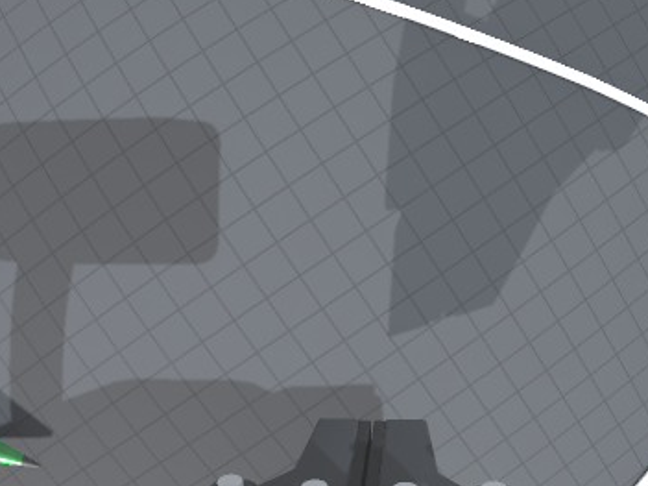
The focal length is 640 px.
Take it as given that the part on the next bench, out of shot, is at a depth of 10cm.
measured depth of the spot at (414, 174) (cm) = 16
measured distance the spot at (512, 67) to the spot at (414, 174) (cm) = 4
